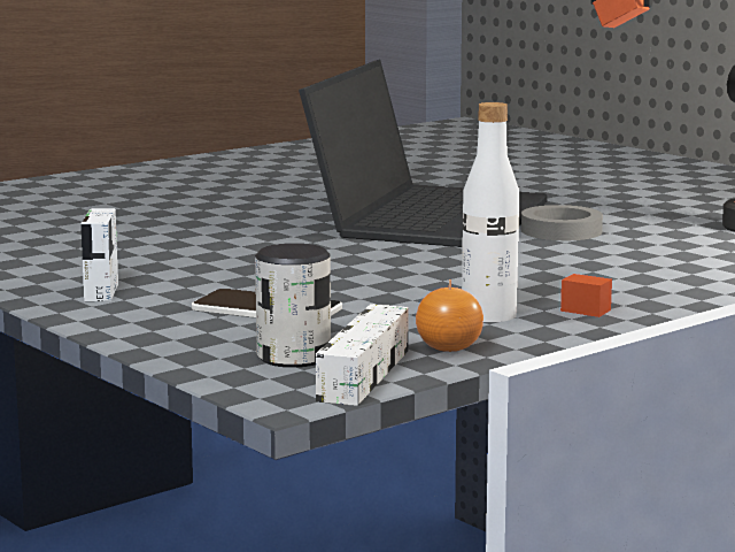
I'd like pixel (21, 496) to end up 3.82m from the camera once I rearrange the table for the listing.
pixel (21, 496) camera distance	3.25m
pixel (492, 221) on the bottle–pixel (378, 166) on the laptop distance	0.59m
